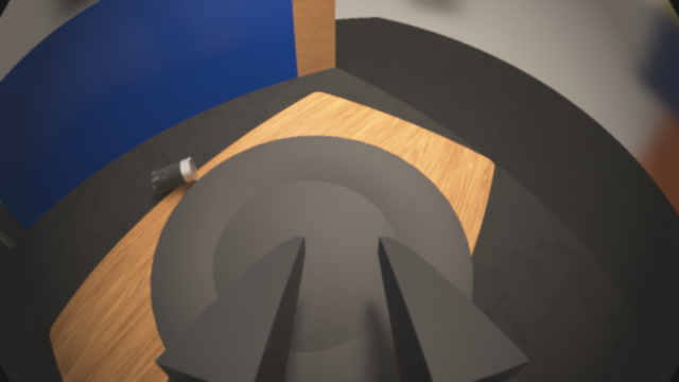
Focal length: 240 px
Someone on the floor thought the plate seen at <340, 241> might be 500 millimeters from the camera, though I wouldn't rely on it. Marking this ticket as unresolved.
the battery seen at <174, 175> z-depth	207 millimeters
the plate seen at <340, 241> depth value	183 millimeters
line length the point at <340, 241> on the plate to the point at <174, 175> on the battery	184 millimeters
